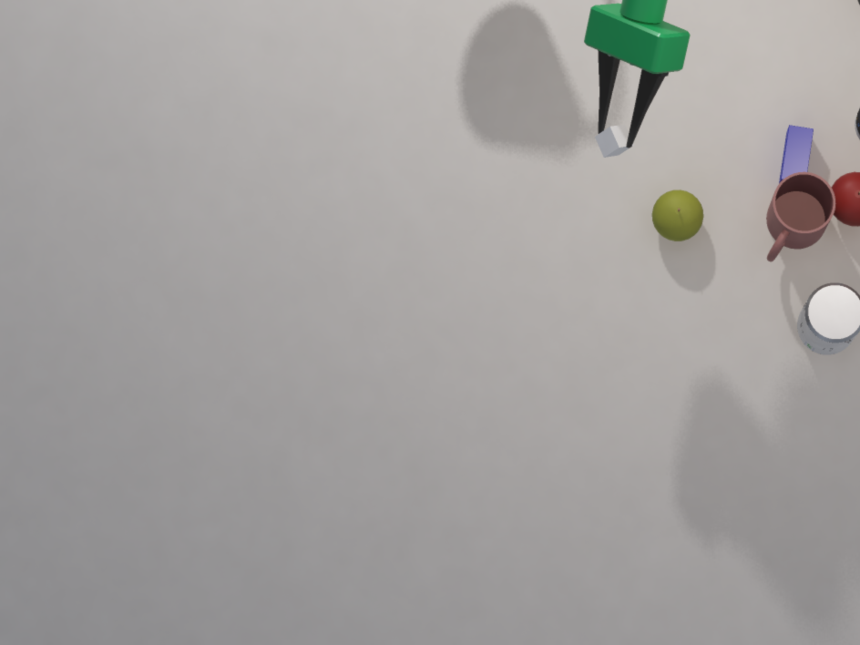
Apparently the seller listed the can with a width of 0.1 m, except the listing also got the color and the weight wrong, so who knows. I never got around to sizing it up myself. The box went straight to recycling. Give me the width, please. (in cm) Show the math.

Depth ~ 287.4 cm
Edge pixels: (807, 300), (855, 336)
Size in the image = sqrt((855 - 807)**2 + (336 - 300)**2) = 60 px
Focal length ~ 2380 px
Physical size = depth * size in the image / focal length = 287.4 * 60 / 2380 = 7.2 cm
